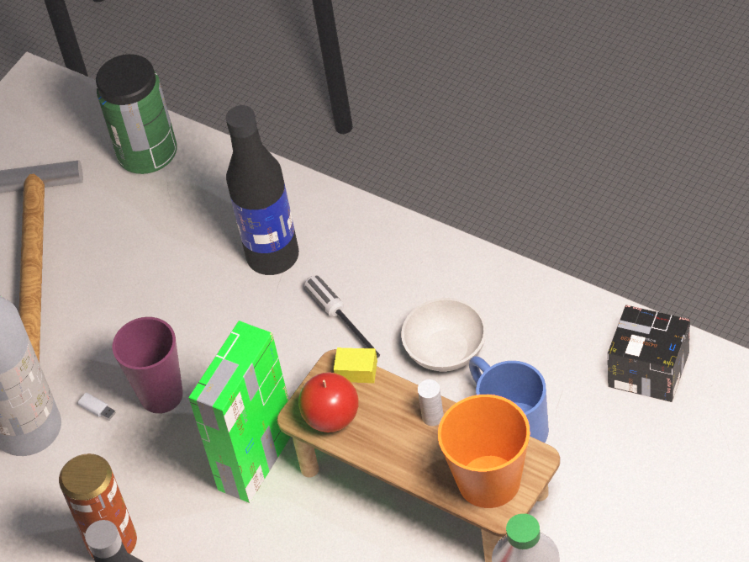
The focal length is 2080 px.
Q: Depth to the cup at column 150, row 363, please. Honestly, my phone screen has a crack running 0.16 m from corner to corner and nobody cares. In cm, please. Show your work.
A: Physical size ≈ 6.0 cm
Edges: (122, 369), (178, 361)
Size in pixels = √((178 - 122)² + (369 - 361)²) = 57 px
Depth = focal length × physical size / size in pixels = 2080 × 6.0 / 57 = 218.9 cm
